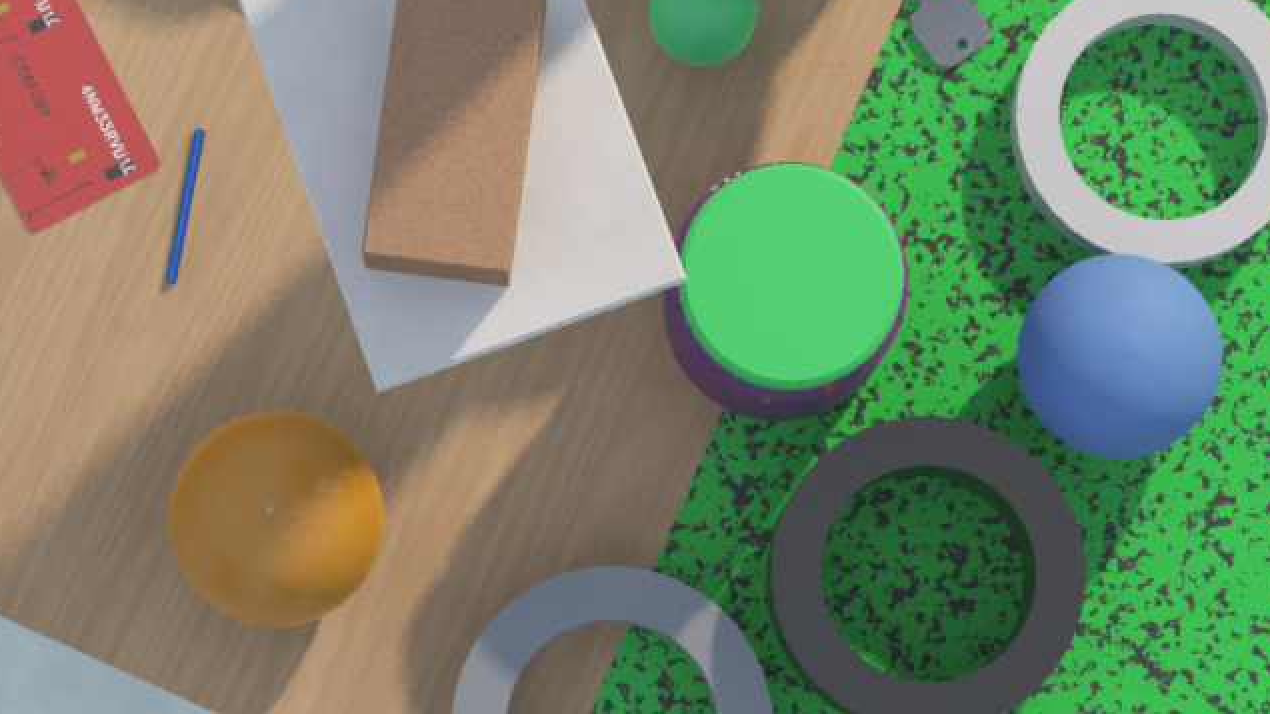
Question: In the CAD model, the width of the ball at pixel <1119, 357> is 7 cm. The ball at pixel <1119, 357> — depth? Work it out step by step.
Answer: Real span = 7.0 cm (given)
Edge pixels: (1047, 284), (1191, 428)
Span in pixels = √((1191 − 1047)² + (428 − 284)²) = 204 px
Focal length ≈ 4880 px
Depth = focal length × real span ÷ span in pixels = 4880 × 7.0 ÷ 204 = 167.5 cm
